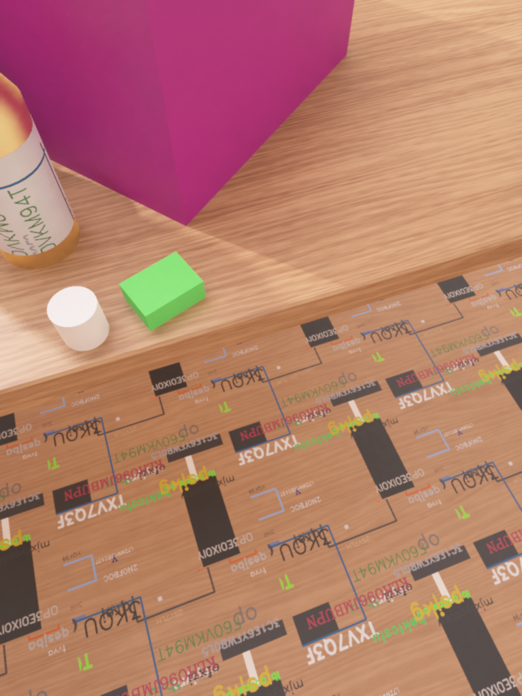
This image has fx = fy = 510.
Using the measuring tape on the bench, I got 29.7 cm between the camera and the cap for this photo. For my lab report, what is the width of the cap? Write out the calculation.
Distance ≈ 29.7 cm (as stated)
Endpoints: (57, 329), (100, 307)
Span in pixels = √((100 - 57)² + (329 - 307)²) = 48 px
Physical span = distance × span in pixels / focal length = 29.7 × 48 / 510 = 2.8 cm
